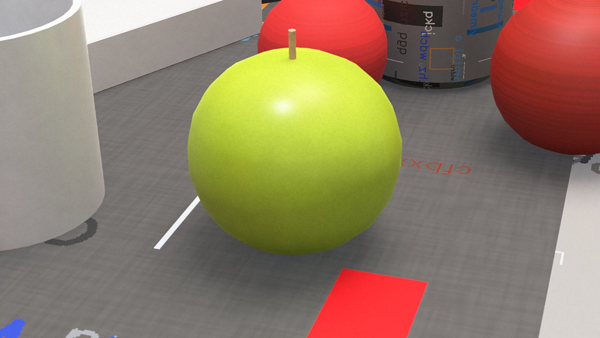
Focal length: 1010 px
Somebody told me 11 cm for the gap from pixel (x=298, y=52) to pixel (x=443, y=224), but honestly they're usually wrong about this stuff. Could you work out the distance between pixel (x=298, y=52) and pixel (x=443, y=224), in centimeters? 8.8 cm
